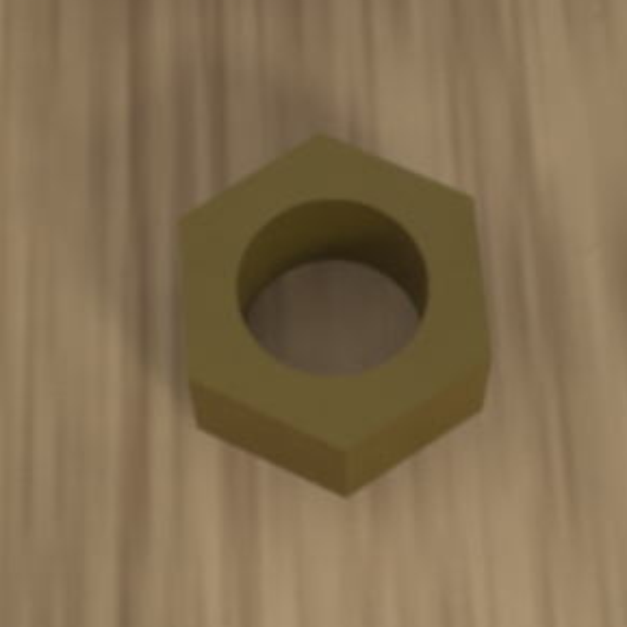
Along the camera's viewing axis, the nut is 0.28 m out.
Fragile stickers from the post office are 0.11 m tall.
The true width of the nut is 0.04 m.
